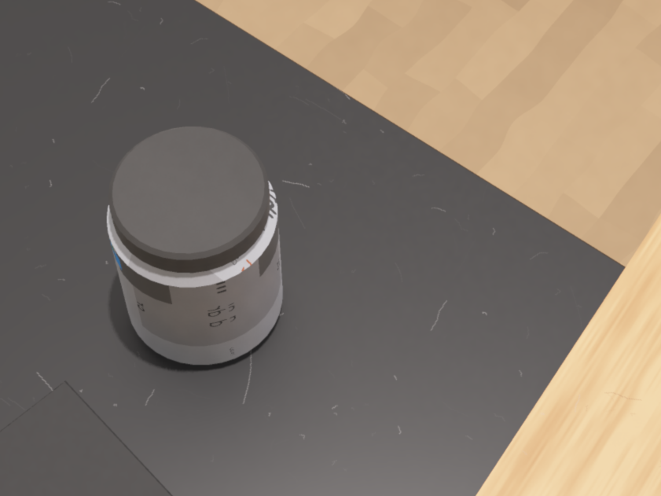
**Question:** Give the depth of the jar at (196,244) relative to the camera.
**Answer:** Relative to the camera, the jar at (196,244) sits at a depth of 61.2 cm.

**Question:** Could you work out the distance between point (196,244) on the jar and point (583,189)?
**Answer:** As the crow flies, point (196,244) on the jar to point (583,189) is 111.1 cm.

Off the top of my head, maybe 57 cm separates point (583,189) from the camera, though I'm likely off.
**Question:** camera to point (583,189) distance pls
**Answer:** In camera coordinates, point (583,189) has a depth of 166.4 cm.

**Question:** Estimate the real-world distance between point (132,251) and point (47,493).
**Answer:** As the crow flies, point (132,251) to point (47,493) is 11 cm.

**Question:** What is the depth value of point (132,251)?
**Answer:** Relative to the camera, point (132,251) sits at a depth of 62.2 cm.

